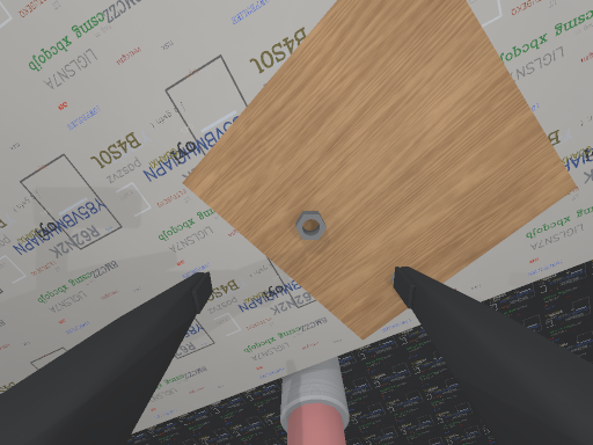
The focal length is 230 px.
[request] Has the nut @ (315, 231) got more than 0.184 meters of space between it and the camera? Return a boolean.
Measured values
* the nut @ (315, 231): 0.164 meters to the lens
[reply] false
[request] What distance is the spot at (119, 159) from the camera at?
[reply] around 0.152 meters
